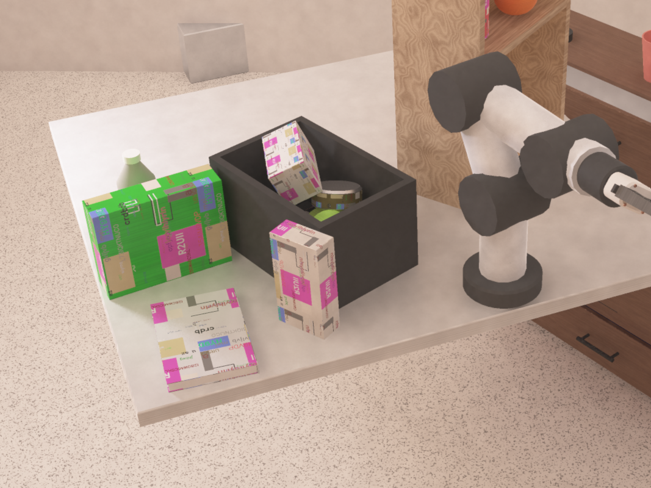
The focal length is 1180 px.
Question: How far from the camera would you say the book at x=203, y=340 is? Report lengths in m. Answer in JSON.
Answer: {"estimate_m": 1.8}

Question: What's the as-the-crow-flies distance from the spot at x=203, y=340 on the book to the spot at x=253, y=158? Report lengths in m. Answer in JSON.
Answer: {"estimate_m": 0.4}

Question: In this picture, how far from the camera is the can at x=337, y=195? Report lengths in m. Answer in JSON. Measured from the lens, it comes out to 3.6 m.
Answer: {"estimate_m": 3.6}

